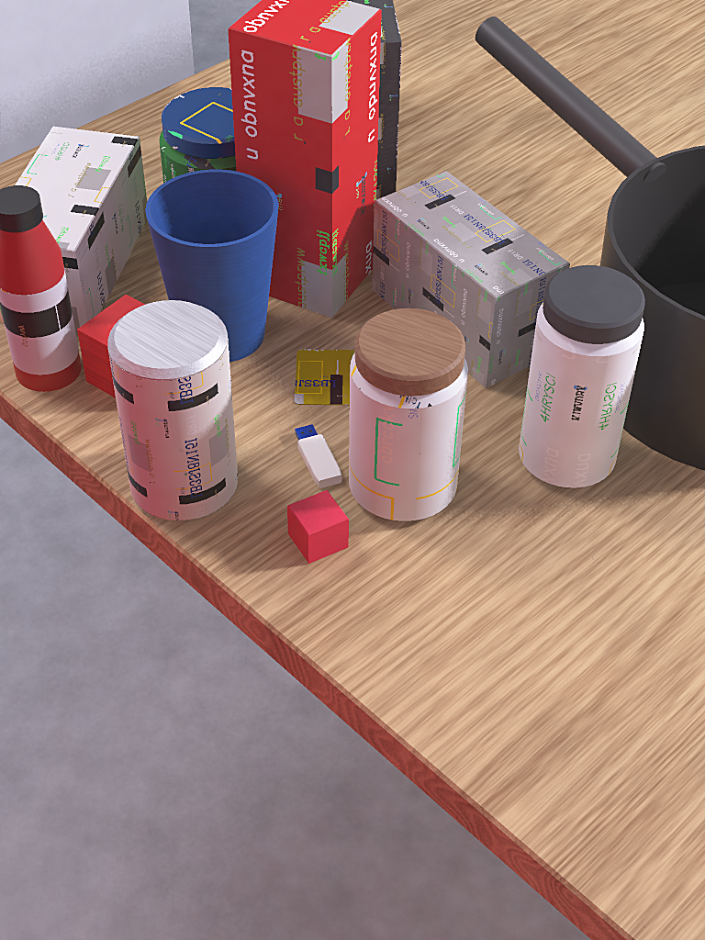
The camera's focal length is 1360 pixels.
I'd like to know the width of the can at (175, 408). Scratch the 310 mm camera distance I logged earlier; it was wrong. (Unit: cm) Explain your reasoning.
Depth ≈ 77.3 cm
Endpoints: (119, 419), (231, 402)
Size in pixels = √((231 - 119)² + (419 - 402)²) = 113 px
Real size = depth · size in pixels / focal length = 77.3 · 113 / 1360 = 6.4 cm
